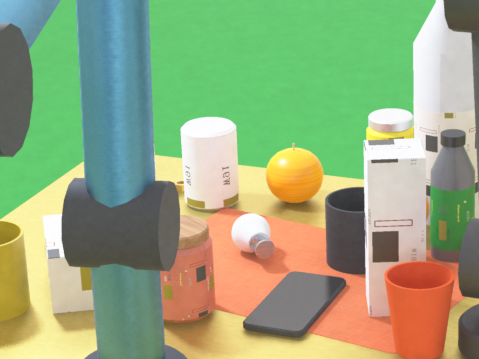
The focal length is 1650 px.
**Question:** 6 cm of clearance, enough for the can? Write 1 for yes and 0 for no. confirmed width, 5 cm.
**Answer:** 1

